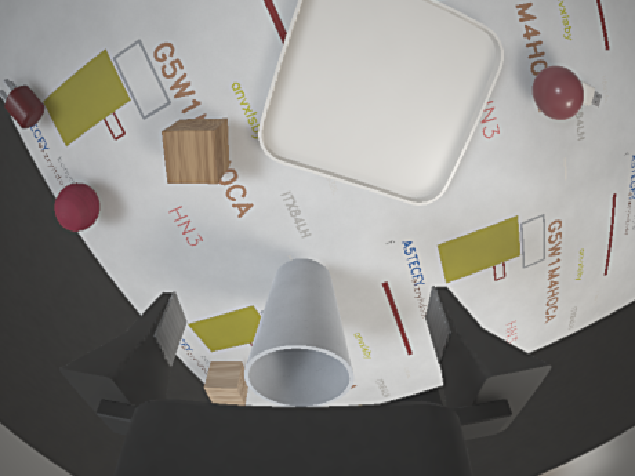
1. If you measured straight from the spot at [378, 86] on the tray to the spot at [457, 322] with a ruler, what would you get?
18.2 cm
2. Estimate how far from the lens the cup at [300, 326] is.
22.5 cm
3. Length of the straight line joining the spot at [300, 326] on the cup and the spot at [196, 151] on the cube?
13.4 cm
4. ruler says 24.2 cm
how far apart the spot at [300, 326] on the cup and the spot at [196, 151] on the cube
24.2 cm
